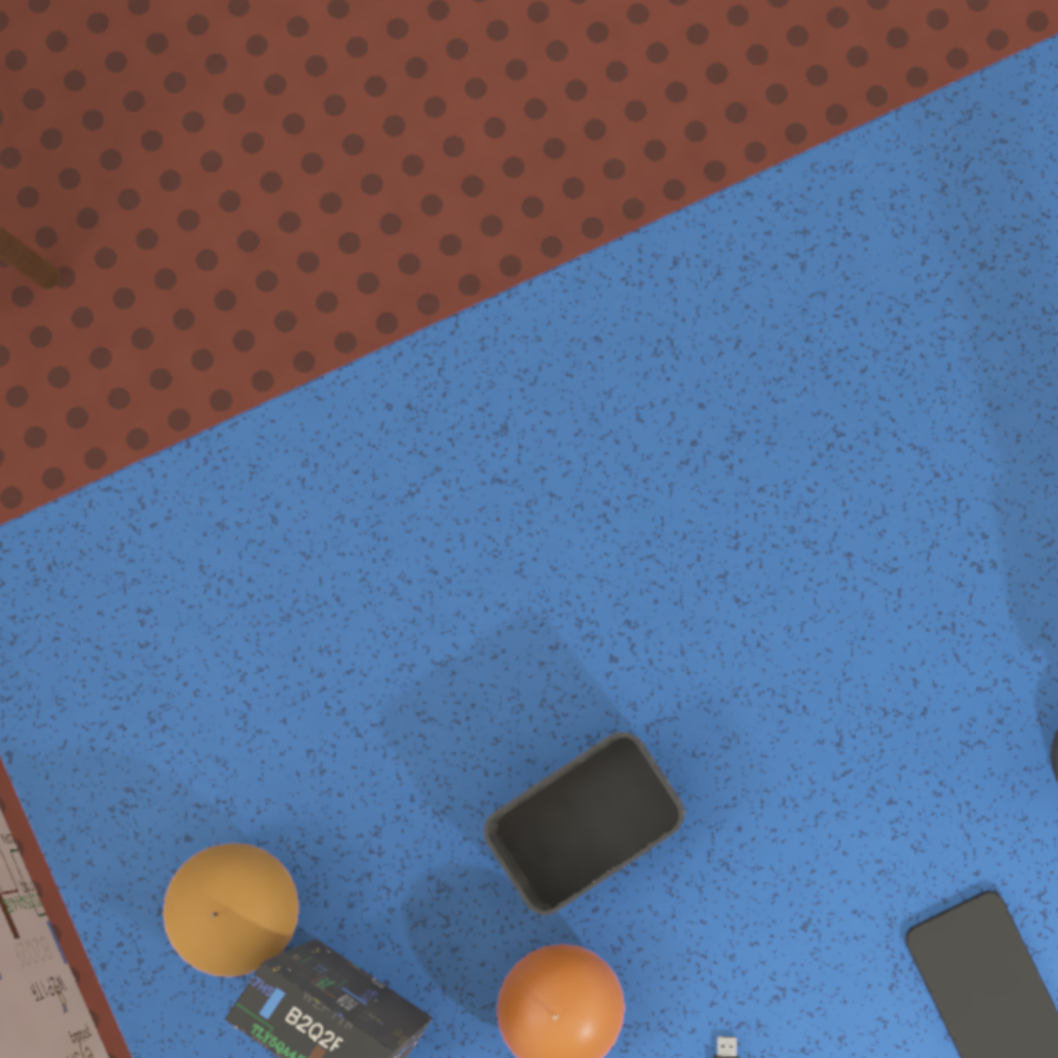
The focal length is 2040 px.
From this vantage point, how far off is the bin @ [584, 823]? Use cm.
131.8 cm
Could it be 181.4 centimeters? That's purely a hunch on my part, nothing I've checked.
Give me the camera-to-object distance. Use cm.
131.8 cm
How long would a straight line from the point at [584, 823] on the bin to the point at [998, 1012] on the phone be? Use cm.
29.1 cm
